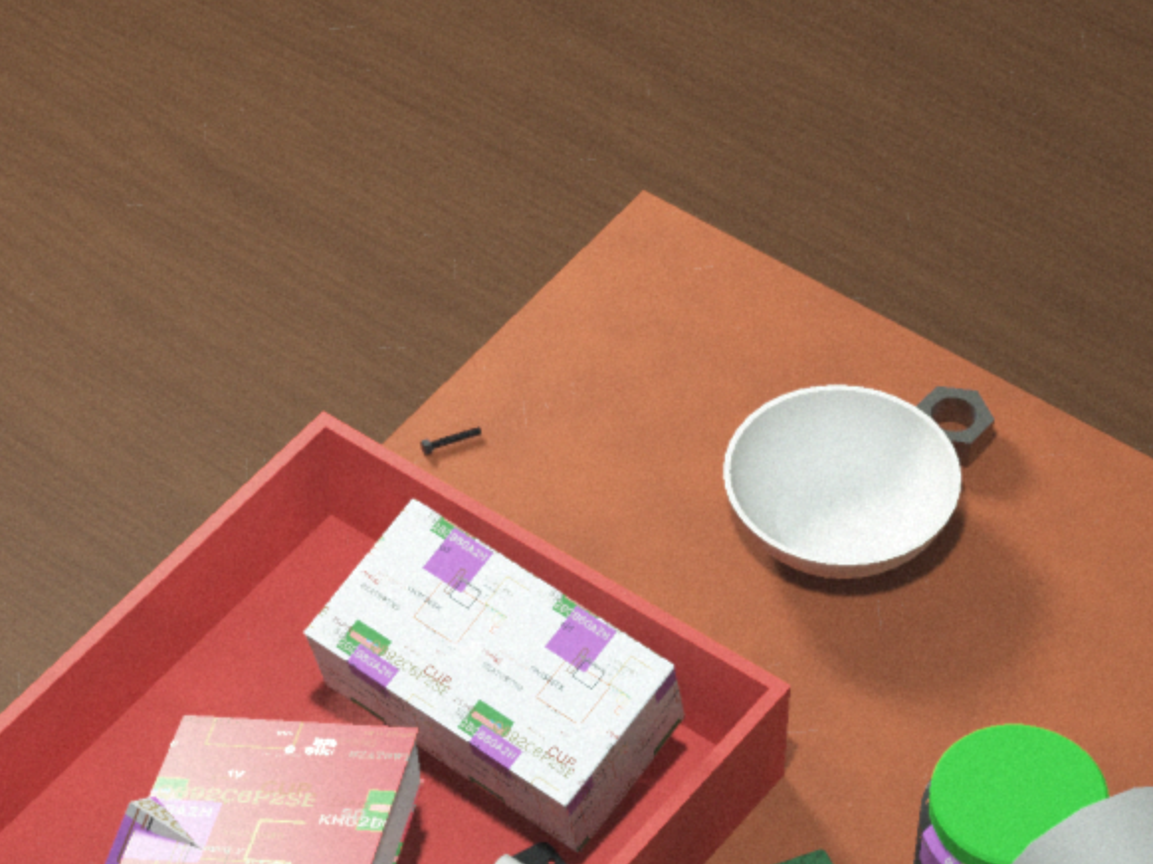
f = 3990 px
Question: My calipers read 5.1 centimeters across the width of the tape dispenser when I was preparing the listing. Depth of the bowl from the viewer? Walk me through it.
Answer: True size ≈ 12.4 cm
Edge pixels: (726, 481), (959, 481)
Size in pixels = 959 - 726 = 233 px
Distance = focal length · true size / size in pixels = 3990 · 12.4 / 233 = 212.3 cm
